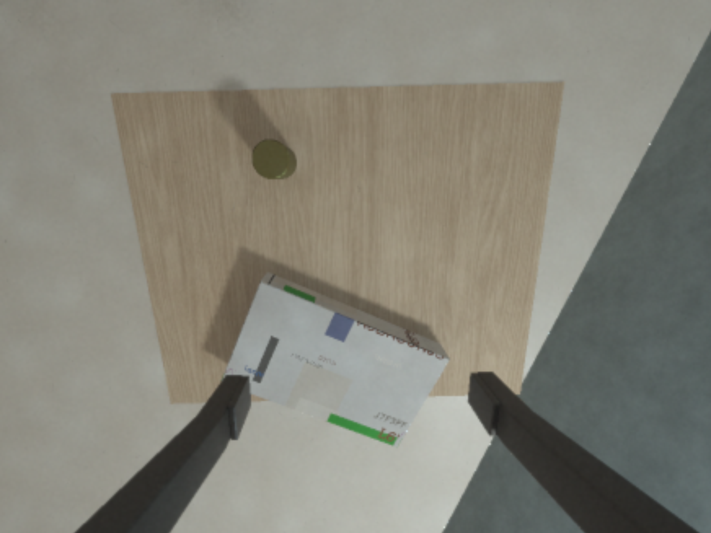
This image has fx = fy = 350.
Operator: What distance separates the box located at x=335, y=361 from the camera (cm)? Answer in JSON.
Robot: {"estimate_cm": 31.8}
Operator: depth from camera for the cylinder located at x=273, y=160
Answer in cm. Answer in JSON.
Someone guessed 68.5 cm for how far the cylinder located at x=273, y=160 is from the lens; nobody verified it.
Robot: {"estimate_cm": 25.8}
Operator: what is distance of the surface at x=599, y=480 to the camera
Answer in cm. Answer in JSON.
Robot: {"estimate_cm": 8.8}
